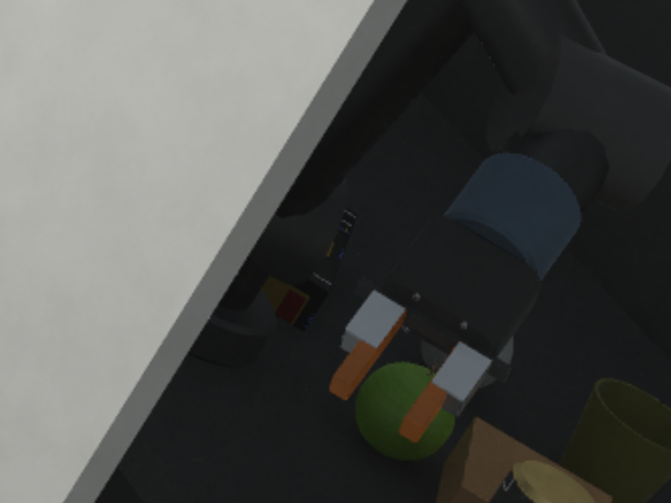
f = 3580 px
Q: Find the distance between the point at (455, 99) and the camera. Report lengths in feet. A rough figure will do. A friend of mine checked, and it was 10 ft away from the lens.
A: 10 ft, going by the figure you gave.
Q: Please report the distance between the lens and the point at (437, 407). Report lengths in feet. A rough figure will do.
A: The depth is 7 ft.
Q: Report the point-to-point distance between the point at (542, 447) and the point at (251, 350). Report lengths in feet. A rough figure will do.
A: It comes to 1 ft.
